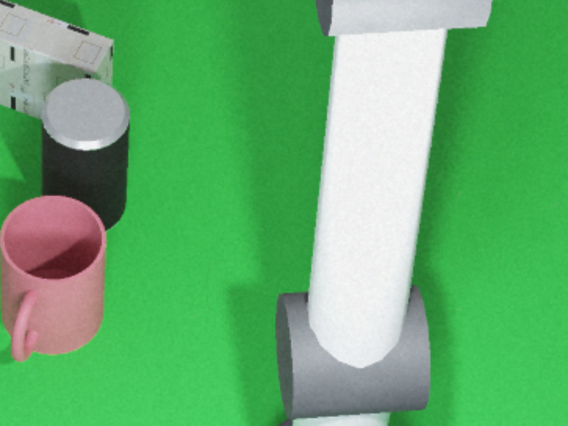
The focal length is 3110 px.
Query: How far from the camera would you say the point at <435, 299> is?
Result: 2.39 metres
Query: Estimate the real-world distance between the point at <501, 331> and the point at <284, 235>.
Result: 0.18 metres
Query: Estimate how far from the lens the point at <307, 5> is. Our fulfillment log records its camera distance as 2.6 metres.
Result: 2.6 metres
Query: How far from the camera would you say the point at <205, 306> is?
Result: 2.42 metres
